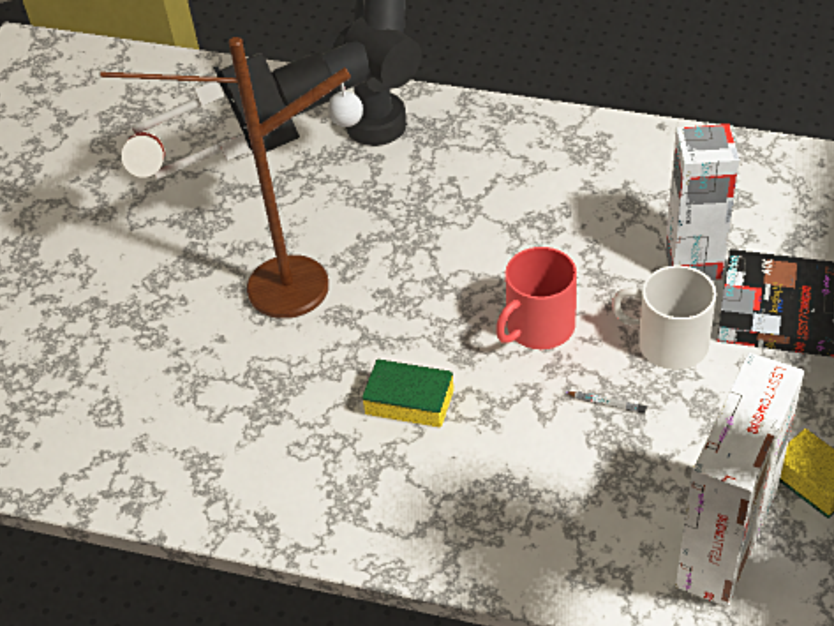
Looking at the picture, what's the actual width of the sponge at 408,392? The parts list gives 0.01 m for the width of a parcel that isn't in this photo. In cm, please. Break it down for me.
Distance ≈ 163.0 cm
Endpoints: (403, 421), (413, 365)
Span in pixels = √((413 - 403)² + (421 - 365)²) = 57 px
Focal length ≈ 1390 px
Actual span = distance · span in pixels / focal length = 163.0 · 57 / 1390 = 6.7 cm
